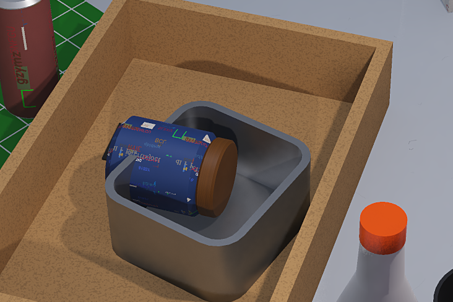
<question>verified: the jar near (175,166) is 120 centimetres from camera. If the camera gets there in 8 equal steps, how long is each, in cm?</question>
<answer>15 centimetres</answer>
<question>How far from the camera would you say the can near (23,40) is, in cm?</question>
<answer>~127.8 centimetres</answer>
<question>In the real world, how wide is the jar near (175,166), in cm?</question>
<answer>~7.1 centimetres</answer>
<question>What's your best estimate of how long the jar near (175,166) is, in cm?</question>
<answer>~11 centimetres</answer>
